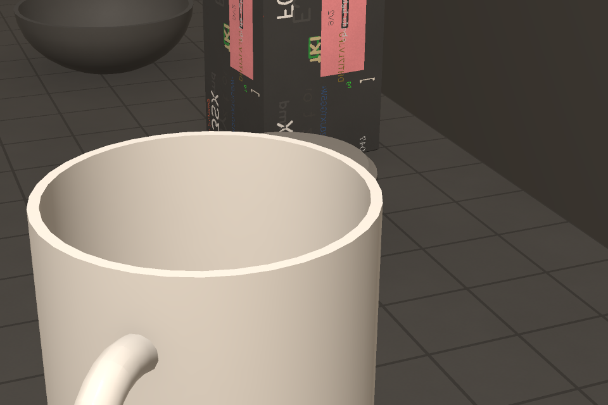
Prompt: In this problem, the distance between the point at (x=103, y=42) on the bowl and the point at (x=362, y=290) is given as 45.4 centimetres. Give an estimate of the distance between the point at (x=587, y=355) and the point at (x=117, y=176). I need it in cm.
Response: Approx. 20.1 centimeters.

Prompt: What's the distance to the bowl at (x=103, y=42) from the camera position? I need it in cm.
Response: Approx. 67.8 centimeters.

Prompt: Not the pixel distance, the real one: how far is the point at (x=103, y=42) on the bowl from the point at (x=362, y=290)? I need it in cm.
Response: 45.4 centimeters.

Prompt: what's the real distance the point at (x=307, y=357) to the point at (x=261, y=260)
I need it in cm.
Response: Approx. 8 centimeters.

